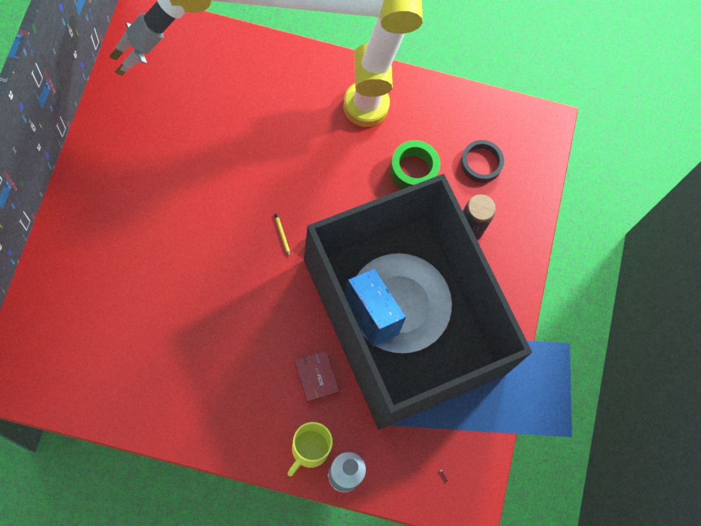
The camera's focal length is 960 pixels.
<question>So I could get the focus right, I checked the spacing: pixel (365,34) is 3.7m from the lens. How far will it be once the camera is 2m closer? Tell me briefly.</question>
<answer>It works out to 1.7m.</answer>
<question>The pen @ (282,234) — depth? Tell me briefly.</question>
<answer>That's 2.57m.</answer>
